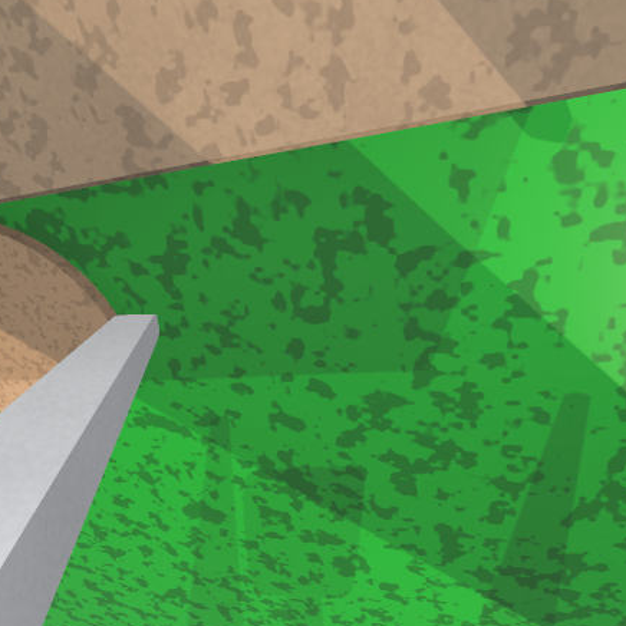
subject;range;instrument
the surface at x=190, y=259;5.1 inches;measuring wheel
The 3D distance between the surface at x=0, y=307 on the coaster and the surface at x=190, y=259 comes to 2.6 inches.
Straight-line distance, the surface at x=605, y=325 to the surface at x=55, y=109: 4.4 inches.
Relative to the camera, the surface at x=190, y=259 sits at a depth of 5.1 inches.
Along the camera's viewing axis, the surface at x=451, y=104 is 1.8 inches out.
